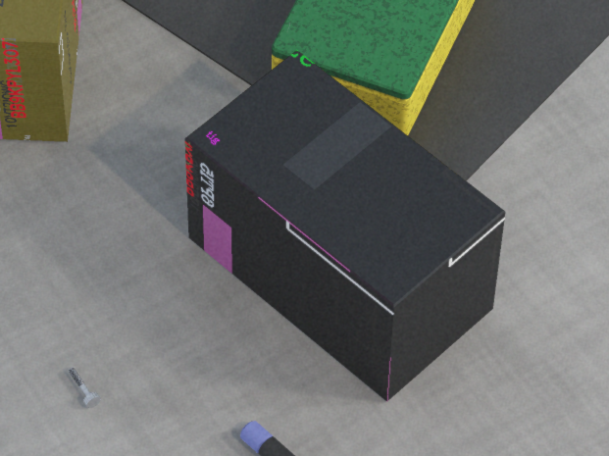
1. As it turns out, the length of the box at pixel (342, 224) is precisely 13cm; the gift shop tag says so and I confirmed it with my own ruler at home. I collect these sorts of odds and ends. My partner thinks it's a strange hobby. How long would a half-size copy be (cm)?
6.5 cm.
